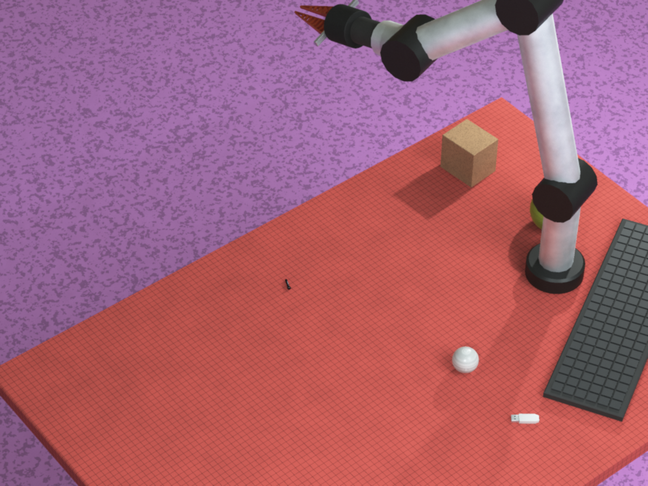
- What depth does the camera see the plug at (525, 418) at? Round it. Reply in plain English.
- 286 cm or so.
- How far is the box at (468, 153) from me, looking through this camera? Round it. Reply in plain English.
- 320 cm or so.
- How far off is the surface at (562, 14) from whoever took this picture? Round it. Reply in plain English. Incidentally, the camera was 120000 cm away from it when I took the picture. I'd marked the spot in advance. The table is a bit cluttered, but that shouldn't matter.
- I think there's been a mix-up: it looks like 463 cm, not 120000 cm.
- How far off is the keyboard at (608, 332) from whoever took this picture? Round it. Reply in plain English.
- Somewhere near 298 cm.
